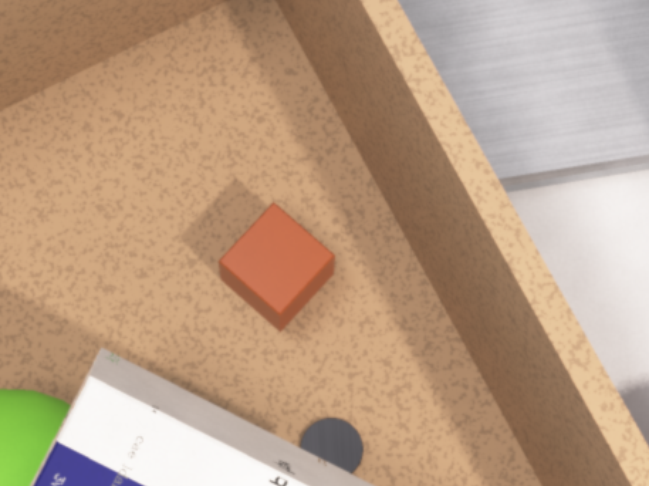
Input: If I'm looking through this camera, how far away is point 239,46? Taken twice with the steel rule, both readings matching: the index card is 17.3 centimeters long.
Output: Estimated at 69.8 centimeters.
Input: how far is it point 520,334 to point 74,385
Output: My estimate is 15 centimeters.
